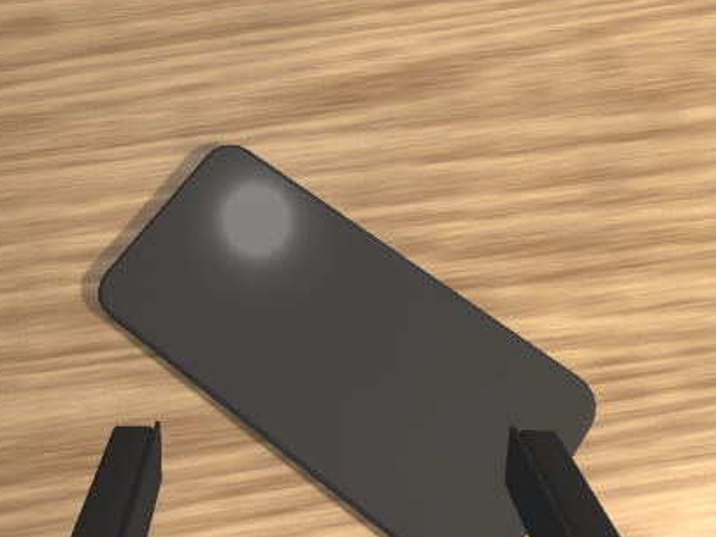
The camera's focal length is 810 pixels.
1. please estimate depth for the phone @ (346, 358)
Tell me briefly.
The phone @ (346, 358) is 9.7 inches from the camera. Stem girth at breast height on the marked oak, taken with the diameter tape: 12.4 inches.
Measured from the camera, the phone @ (346, 358) is 9.7 inches away.
